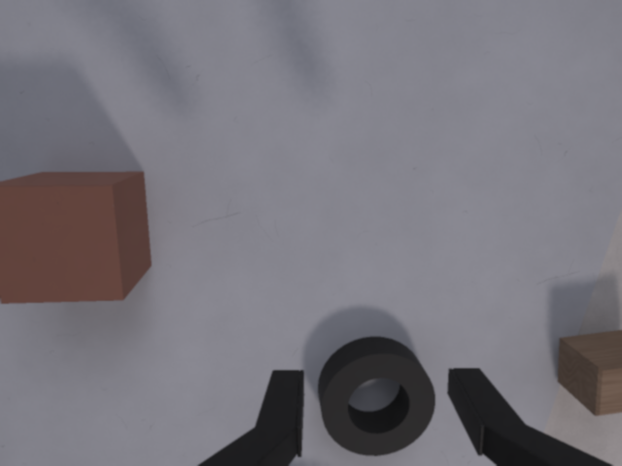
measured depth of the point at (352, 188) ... 23 cm
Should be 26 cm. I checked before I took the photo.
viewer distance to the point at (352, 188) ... 26 cm
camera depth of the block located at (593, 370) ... 26 cm
